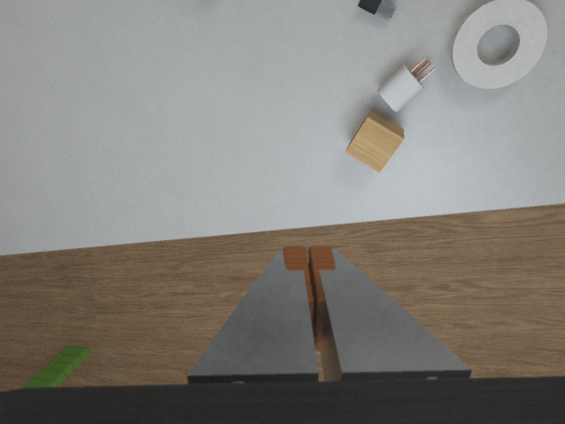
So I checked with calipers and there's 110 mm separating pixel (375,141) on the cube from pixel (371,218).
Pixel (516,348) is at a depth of 1241 mm.
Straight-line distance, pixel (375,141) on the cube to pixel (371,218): 110 mm.
